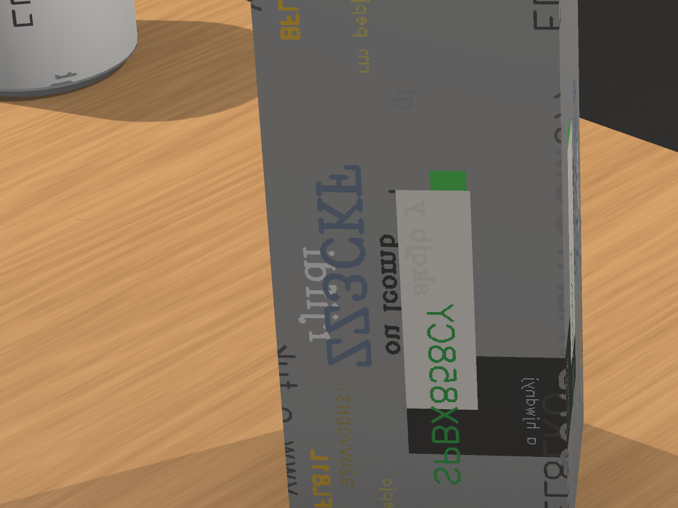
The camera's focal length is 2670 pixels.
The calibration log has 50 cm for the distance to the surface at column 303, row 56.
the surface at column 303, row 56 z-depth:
50 cm.
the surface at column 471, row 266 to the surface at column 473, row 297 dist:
0.7 cm.
